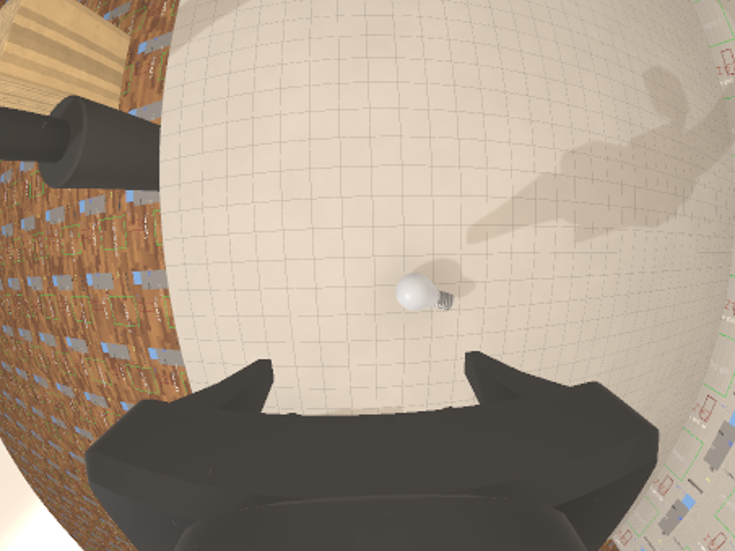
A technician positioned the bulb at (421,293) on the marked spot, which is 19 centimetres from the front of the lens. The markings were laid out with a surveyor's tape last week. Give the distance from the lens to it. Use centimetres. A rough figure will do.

Depth: 19 centimetres.

